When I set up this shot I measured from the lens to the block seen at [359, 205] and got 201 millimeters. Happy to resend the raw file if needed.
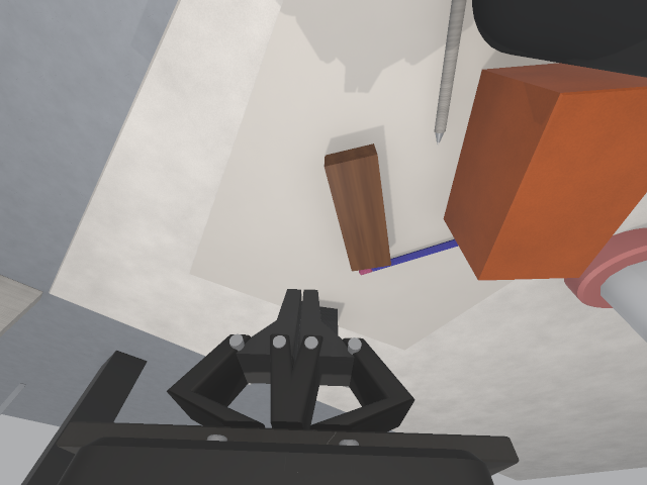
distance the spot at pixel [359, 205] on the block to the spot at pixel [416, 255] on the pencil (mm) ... 89
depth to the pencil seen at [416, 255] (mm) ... 251
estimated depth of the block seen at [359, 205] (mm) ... 201
